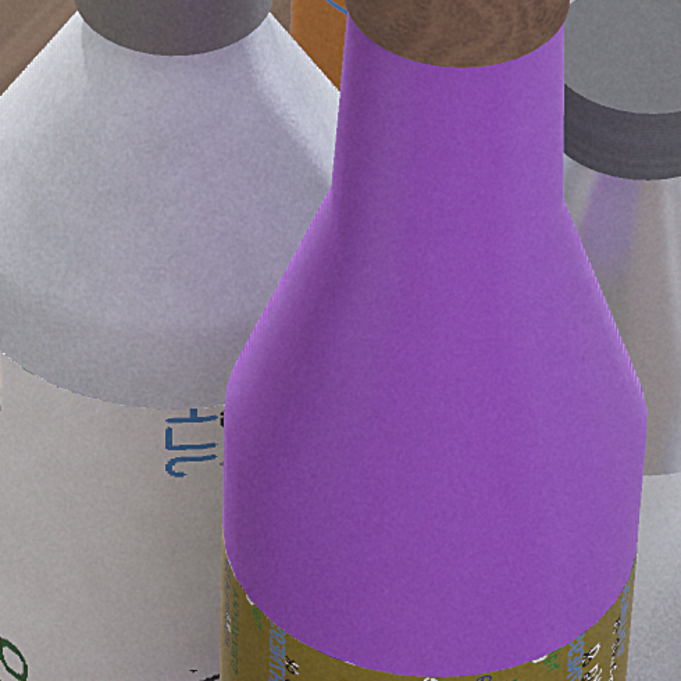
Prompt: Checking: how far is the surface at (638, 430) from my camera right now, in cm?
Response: 78.8

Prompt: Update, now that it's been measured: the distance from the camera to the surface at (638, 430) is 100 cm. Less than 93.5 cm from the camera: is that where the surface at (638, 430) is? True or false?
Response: false

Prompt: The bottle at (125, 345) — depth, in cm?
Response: 106.7

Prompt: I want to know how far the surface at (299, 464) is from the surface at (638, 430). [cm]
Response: 6.3

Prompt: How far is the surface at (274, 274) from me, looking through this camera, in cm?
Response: 106.6

